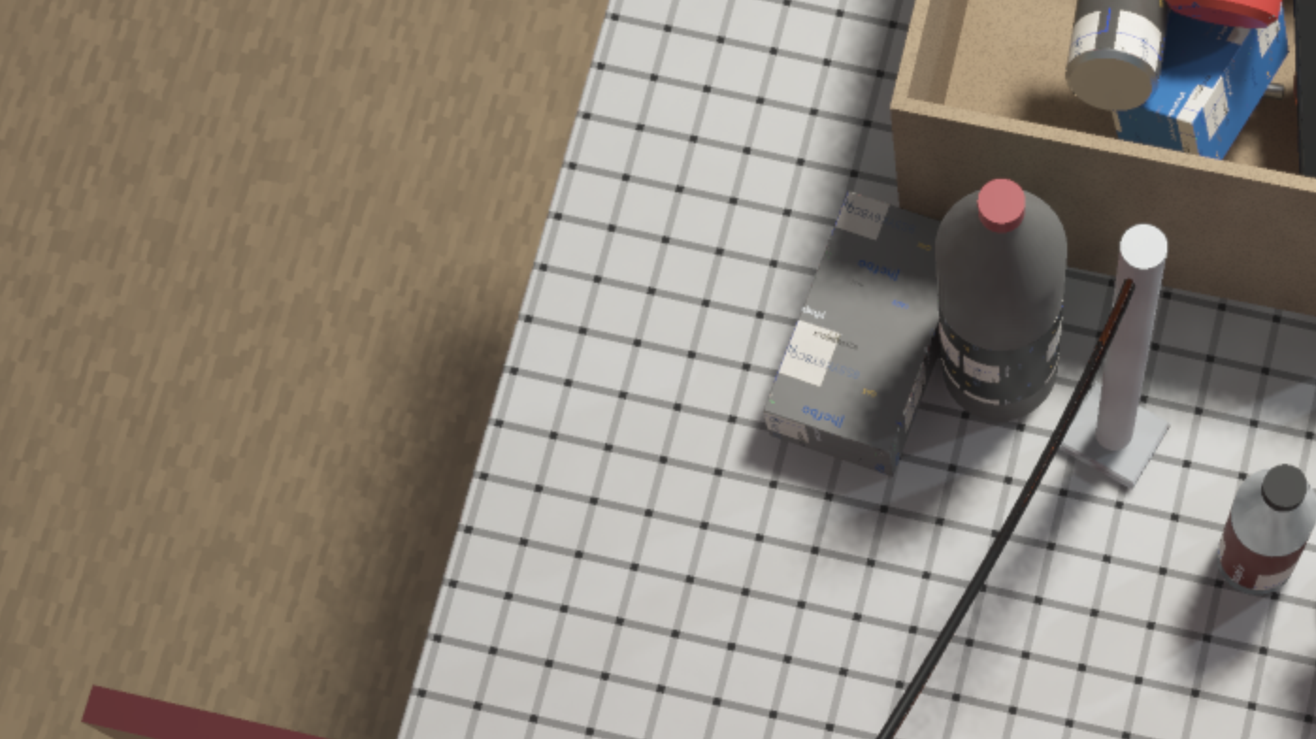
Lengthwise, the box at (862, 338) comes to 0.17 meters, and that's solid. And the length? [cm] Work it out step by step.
True size ~ 17.0 cm, as given
There's nothing to calculate: the length is 17.0 cm.
